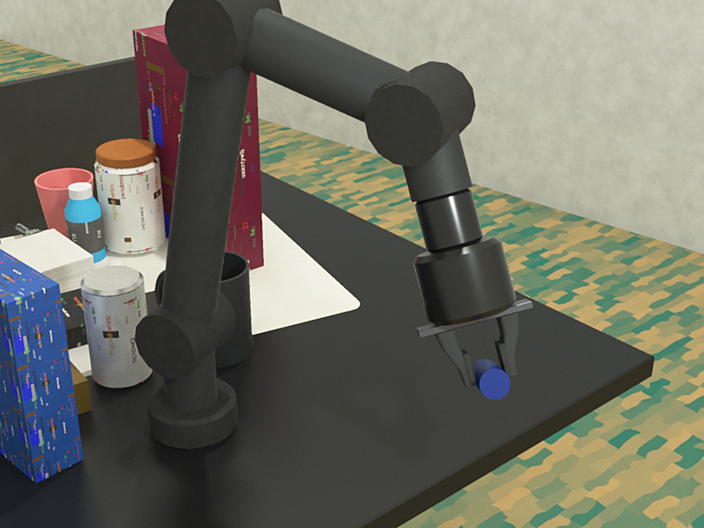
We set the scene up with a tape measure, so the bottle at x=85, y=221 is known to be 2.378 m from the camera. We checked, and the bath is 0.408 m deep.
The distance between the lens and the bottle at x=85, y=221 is 2.378 m.
